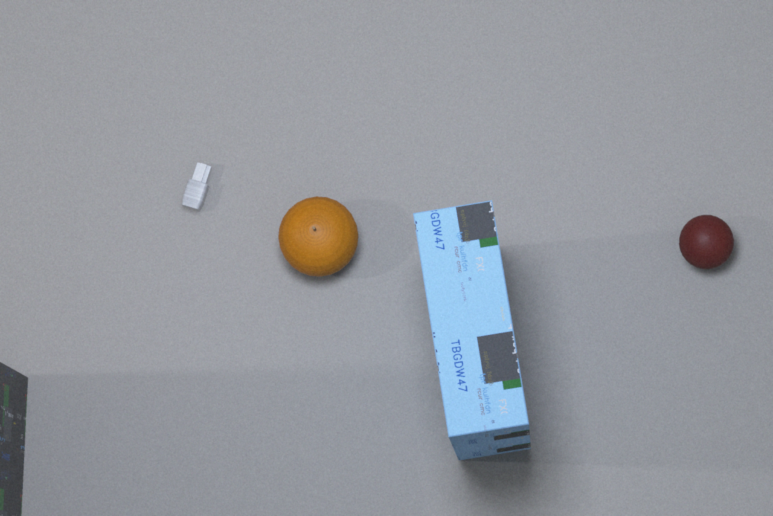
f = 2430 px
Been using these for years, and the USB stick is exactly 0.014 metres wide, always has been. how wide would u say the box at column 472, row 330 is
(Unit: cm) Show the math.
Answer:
Distance ~ 173.2 cm
Edges: (433, 337), (512, 324)
Span in the image = sqrt((512 - 433)**2 + (337 - 324)**2) = 80 px
Physical span = distance * span in the image / focal length = 173.2 * 80 / 2430 = 5.7 cm
